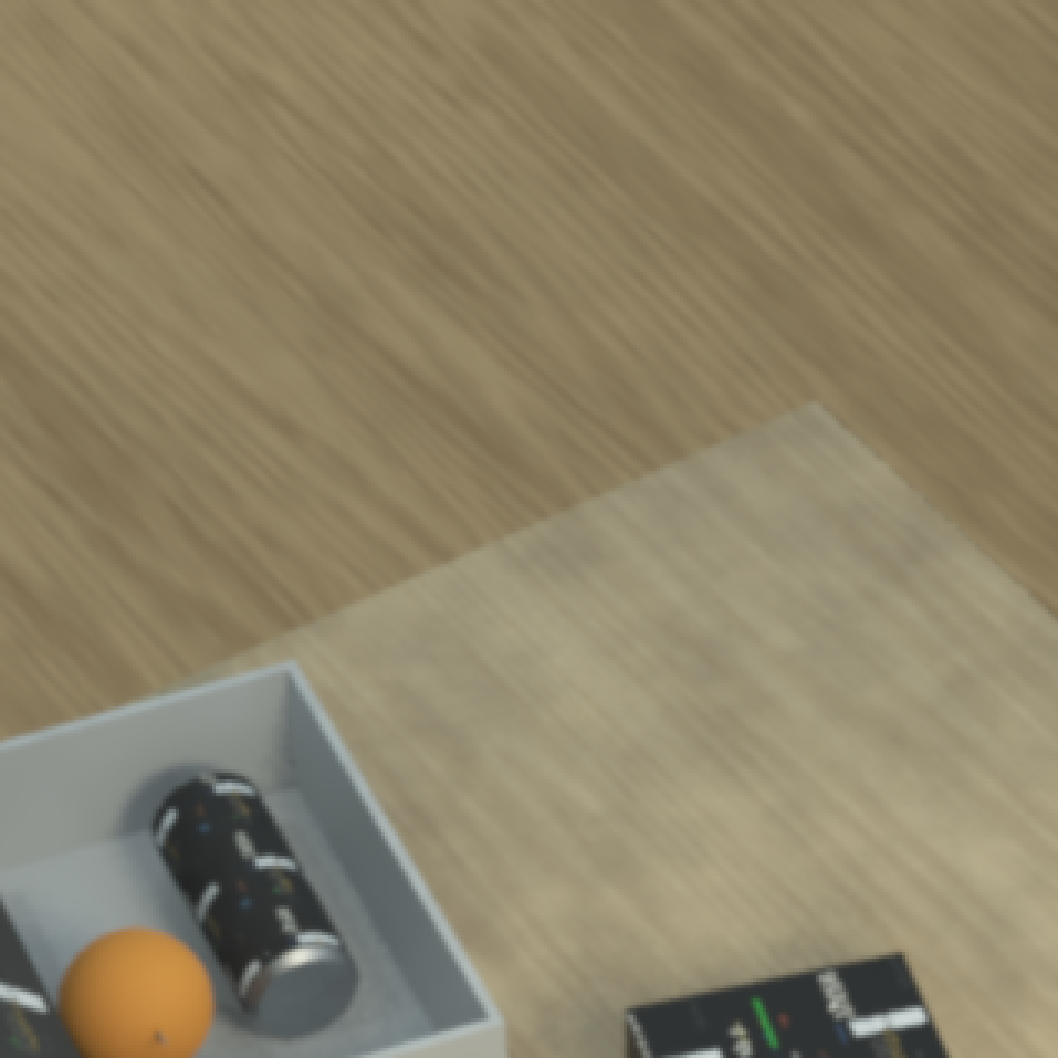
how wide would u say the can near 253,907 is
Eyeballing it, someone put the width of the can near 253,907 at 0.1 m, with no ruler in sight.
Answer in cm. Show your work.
Distance from the camera ≈ 319.3 cm
Opposite edges: (205, 931), (307, 876)
Size in pixels = √((307 − 205)² + (931 − 876)²) = 116 px
Focal length ≈ 7200 px
Physical size = distance from the camera × size in pixels / focal length = 319.3 × 116 / 7200 = 5.1 cm
